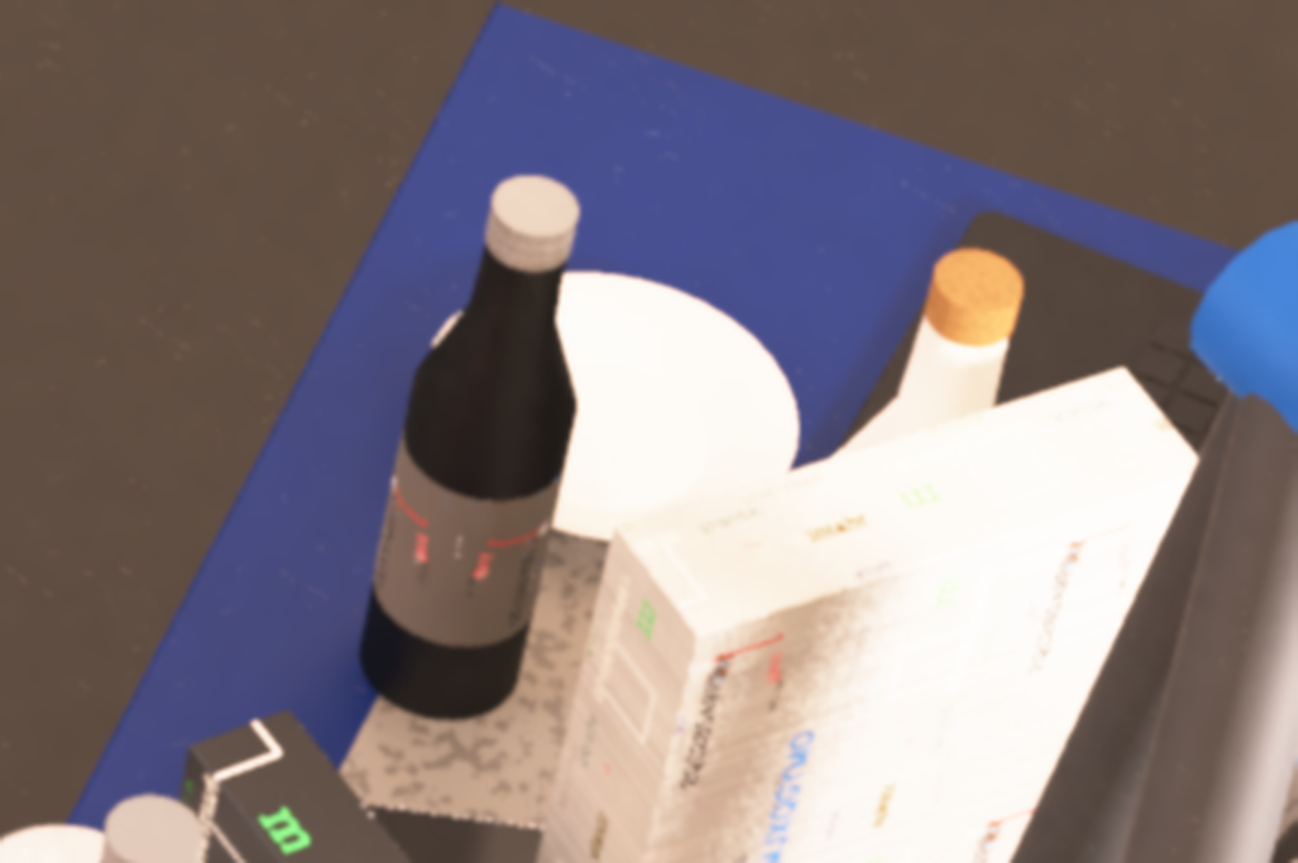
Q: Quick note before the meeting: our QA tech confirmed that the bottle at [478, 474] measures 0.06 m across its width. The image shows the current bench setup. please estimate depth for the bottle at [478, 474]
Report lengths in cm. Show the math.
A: True span ≈ 6.0 cm (given)
Edges: (402, 429), (566, 466)
Span in the image = sqrt((566 - 402)^2 + (466 - 429)^2) = 168 px
Focal length ≈ 7800 px
Depth = focal length * true span / span in the image = 7800 * 6.0 / 168 = 278.6 cm
